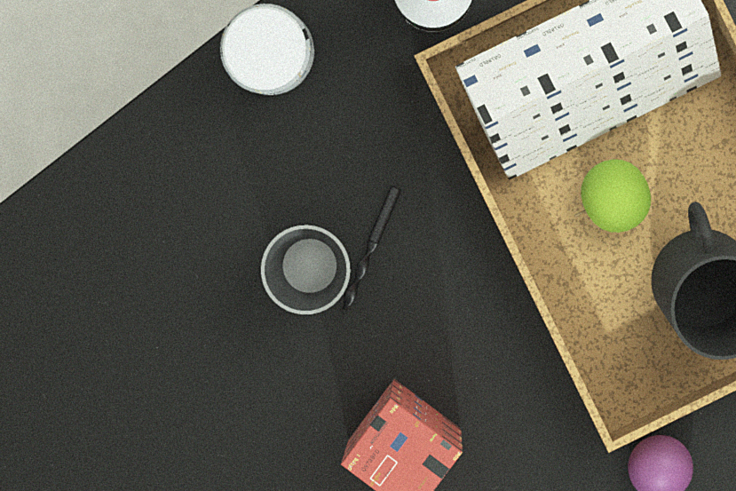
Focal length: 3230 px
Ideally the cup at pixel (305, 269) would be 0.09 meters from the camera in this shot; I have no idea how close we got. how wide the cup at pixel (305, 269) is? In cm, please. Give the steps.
Depth ≈ 277.9 cm
Edge pixels: (261, 269), (349, 269)
Apparent size = 349 − 261 = 88 px
Actual size = depth × apparent size ÷ focal length = 277.9 × 88 ÷ 3230 = 7.6 cm
